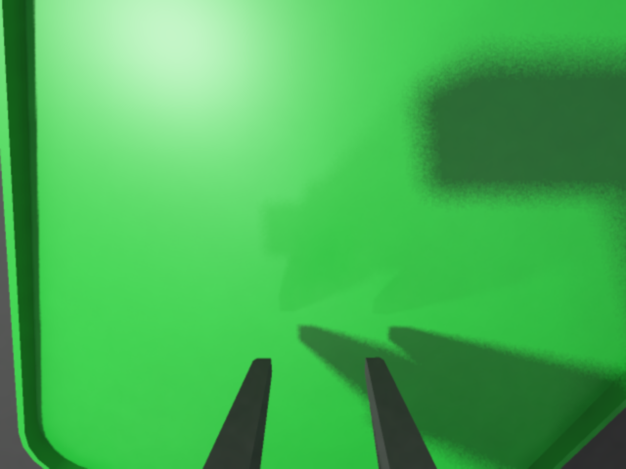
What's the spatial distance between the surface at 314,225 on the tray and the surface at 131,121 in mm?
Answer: 66
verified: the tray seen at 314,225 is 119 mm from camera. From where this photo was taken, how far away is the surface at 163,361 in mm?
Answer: 150
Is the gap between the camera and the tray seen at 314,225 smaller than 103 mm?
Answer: no
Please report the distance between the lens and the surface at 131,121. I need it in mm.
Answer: 107
